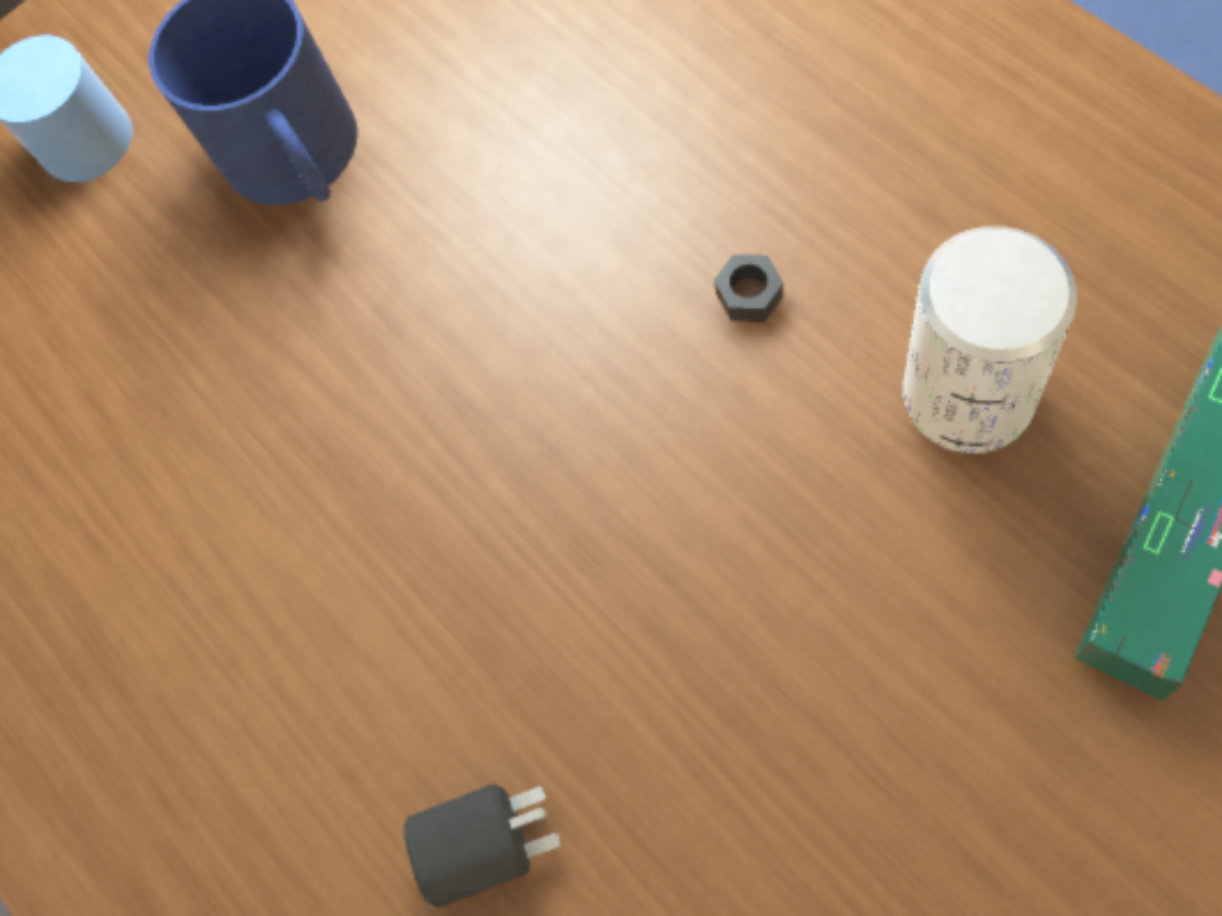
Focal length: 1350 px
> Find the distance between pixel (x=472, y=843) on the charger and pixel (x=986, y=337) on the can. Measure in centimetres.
Roughly 31.6 cm.
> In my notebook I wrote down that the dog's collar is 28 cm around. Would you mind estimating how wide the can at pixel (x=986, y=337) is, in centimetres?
Roughly 6.6 cm.
